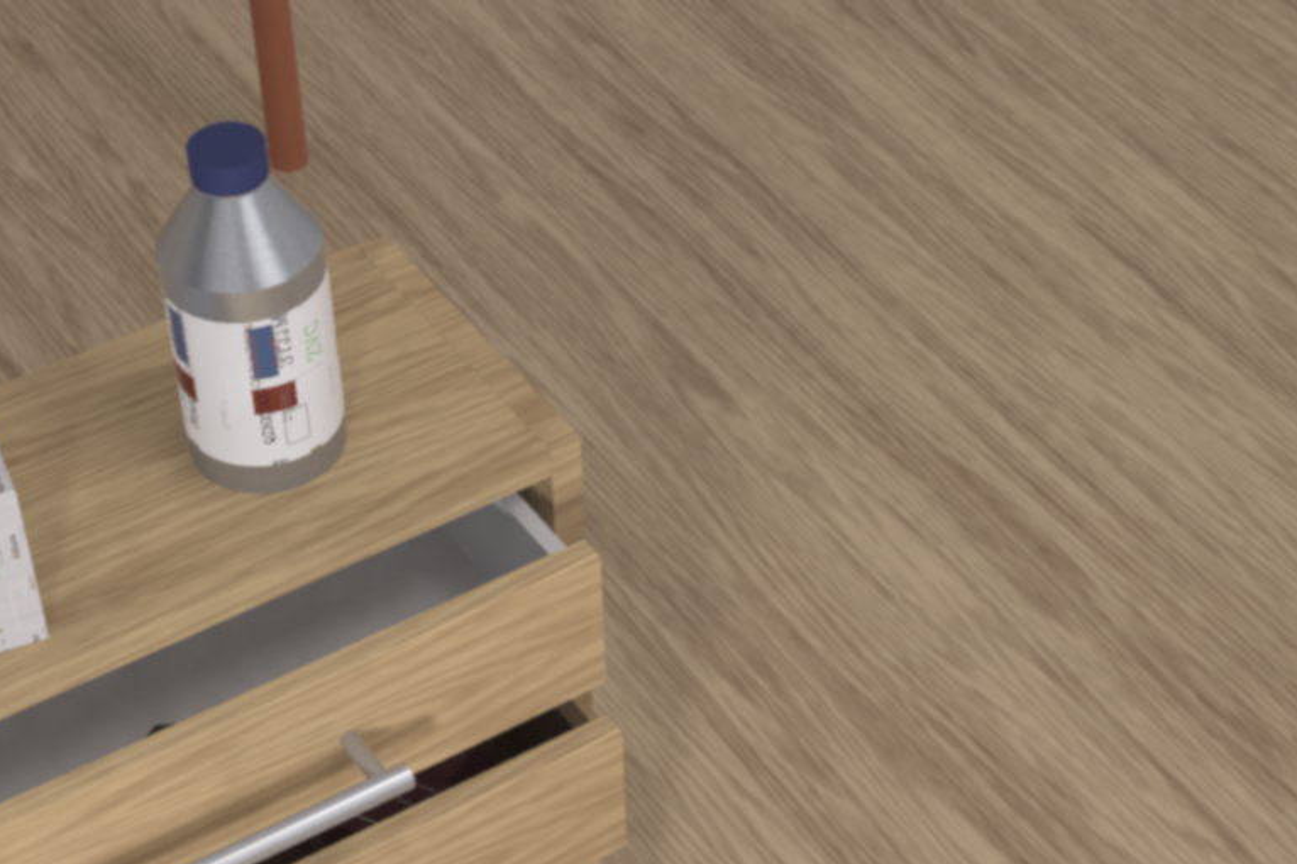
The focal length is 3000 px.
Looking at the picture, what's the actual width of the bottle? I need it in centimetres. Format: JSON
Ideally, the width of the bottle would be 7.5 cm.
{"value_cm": 6.2}

